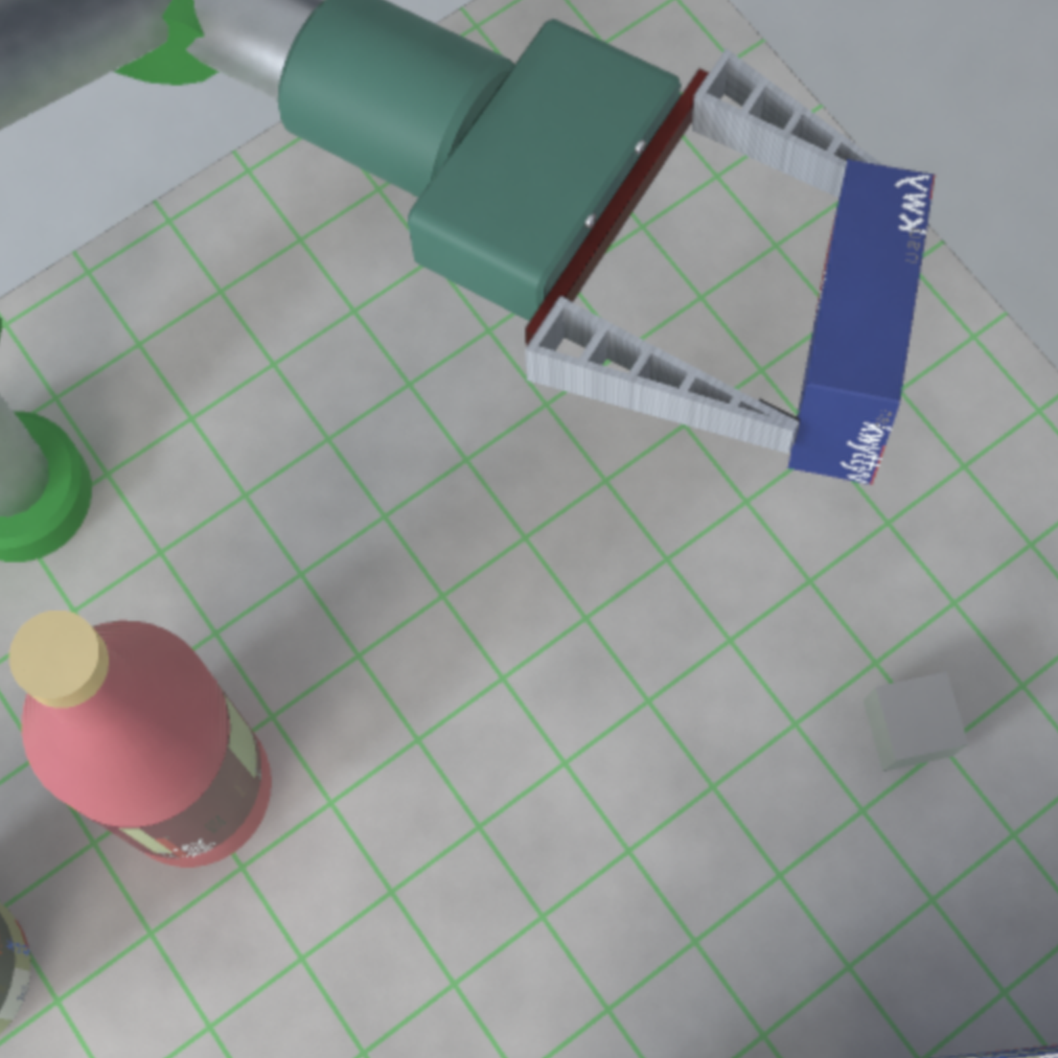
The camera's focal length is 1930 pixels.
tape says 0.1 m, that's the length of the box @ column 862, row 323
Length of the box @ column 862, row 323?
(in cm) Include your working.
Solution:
Actual span ≈ 10.0 cm, as given
There's nothing to calculate: the length is 10.0 cm.
